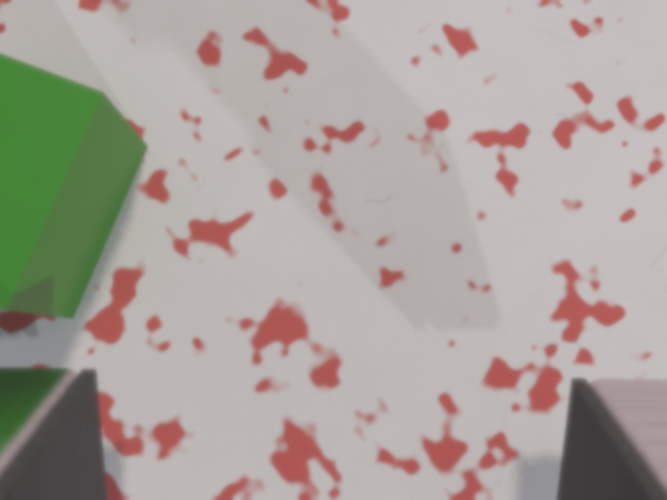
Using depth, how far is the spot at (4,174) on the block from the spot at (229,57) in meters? 0.049 m
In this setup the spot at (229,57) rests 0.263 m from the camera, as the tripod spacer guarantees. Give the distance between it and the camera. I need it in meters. 0.263 m
